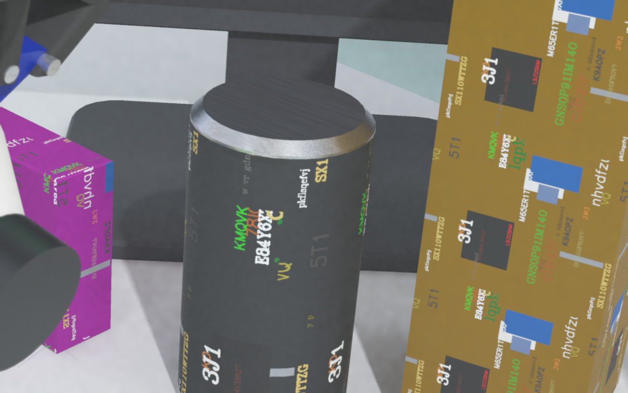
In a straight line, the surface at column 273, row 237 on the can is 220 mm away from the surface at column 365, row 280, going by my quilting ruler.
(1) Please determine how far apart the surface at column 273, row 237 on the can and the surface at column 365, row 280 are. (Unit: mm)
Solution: 220 mm
